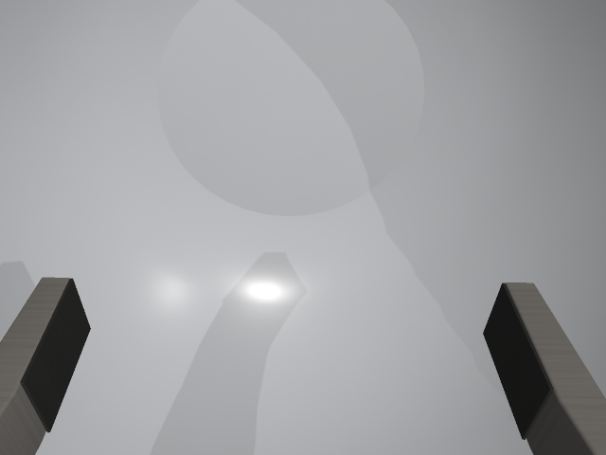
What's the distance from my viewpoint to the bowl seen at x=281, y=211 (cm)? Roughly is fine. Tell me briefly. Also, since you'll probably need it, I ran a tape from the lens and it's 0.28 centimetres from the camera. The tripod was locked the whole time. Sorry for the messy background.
0.28 centimetres can't be right. It looks like about 16 centimetres.
